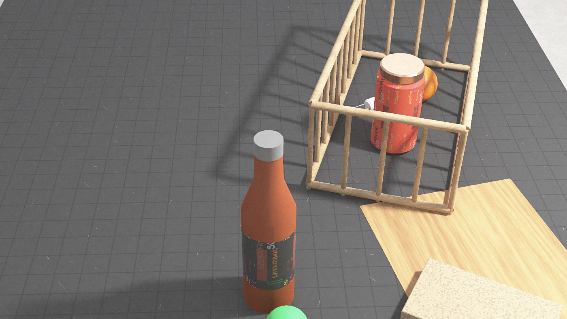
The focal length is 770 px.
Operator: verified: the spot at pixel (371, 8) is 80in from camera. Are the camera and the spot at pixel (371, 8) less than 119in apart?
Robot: Yes
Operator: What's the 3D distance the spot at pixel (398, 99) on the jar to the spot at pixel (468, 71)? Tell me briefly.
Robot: It comes to 15in.
